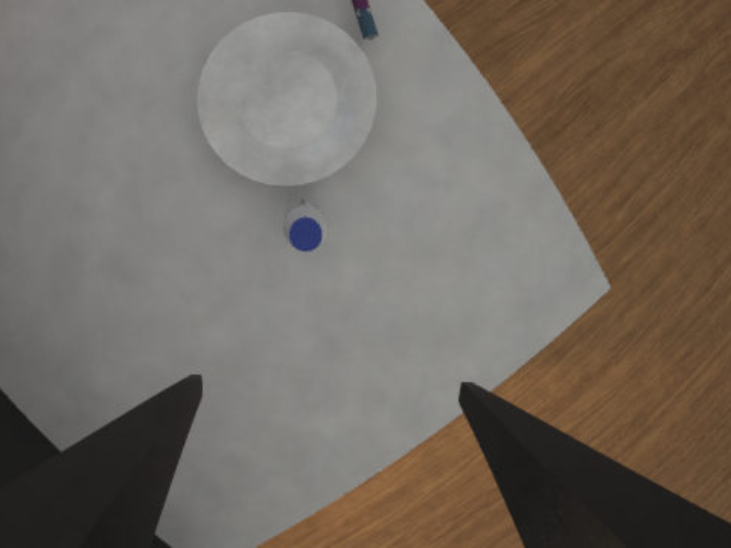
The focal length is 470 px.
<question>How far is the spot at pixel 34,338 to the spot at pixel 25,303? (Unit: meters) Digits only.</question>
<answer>0.052</answer>
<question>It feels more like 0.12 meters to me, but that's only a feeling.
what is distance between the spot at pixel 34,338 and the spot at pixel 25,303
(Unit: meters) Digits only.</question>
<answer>0.052</answer>
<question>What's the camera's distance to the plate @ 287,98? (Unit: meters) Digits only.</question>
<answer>0.514</answer>
